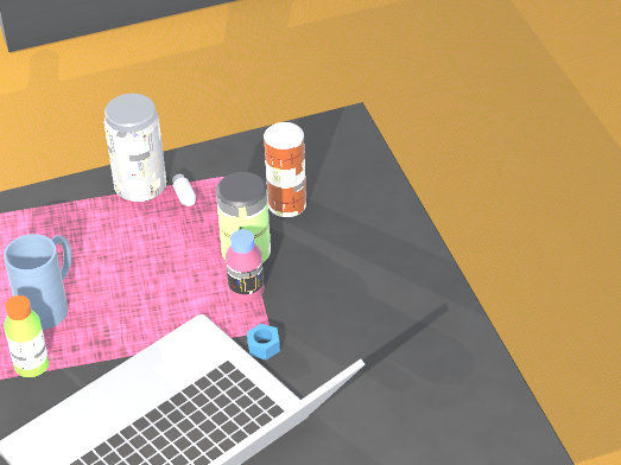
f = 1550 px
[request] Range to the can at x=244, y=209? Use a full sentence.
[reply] In camera coordinates, the can at x=244, y=209 has a depth of 1.98 m.
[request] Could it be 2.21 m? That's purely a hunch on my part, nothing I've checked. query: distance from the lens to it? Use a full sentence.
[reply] The distance between the lens and the can at x=244, y=209 is 1.98 m.
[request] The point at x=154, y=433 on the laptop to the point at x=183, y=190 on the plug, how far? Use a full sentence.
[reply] Measured in 3D, the distance from the point at x=154, y=433 on the laptop to the point at x=183, y=190 on the plug is 0.42 m.
